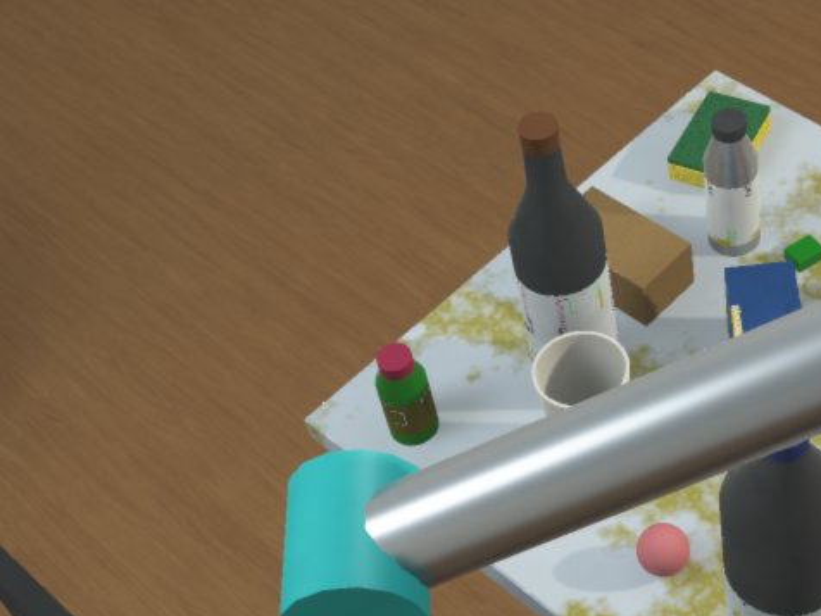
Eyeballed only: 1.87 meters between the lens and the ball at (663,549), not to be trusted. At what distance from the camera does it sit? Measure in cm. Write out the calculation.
Real size ≈ 4.0 cm
Edge pixels: (637, 550), (689, 550)
Apparent size = 689 − 637 = 52 px
Focal length ≈ 1720 px
Distance = focal length × real size ÷ apparent size = 1720 × 4.0 ÷ 52 = 132.3 cm
